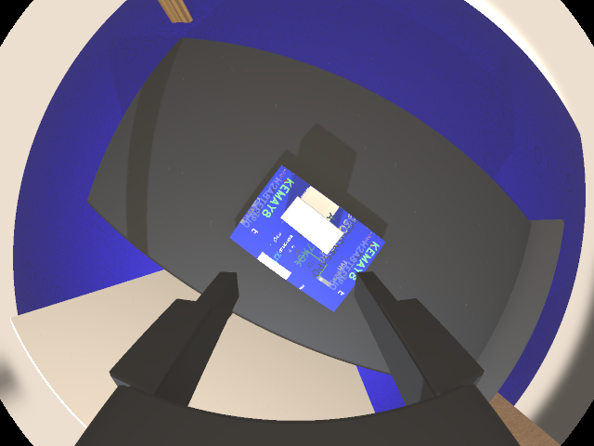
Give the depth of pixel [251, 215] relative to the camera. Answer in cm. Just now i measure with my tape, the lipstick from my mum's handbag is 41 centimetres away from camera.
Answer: 33.7 centimetres
